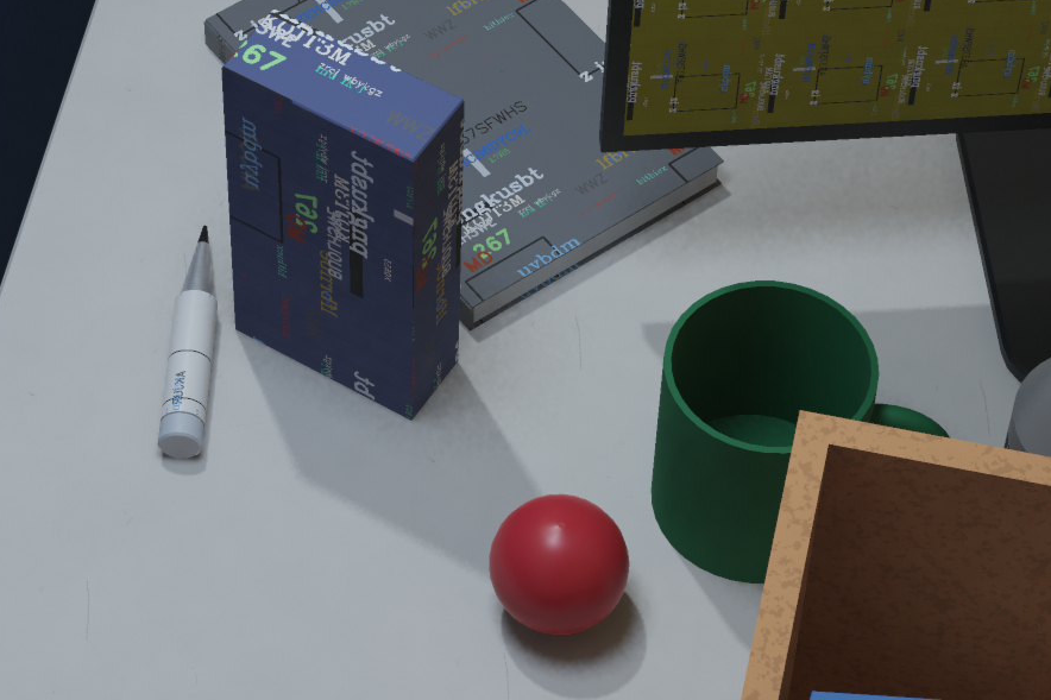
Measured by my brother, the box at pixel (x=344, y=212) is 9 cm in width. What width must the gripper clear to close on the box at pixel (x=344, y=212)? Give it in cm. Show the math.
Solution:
True span ≈ 9.0 cm, as given
Answer: 9.0 cm
